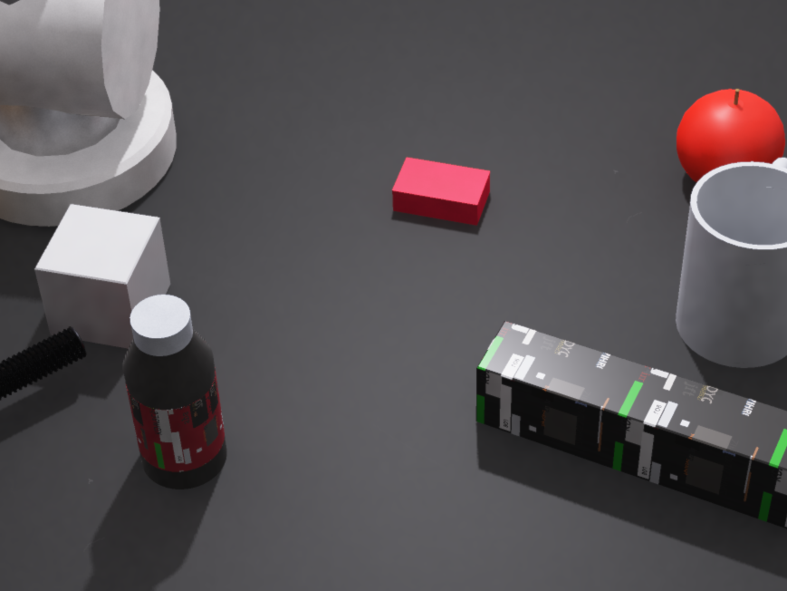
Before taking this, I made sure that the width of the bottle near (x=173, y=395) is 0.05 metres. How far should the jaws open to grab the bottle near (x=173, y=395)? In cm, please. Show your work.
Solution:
Real size = 5.0 cm (as stated)
No estimate is needed, so the answer is 5.0 cm.
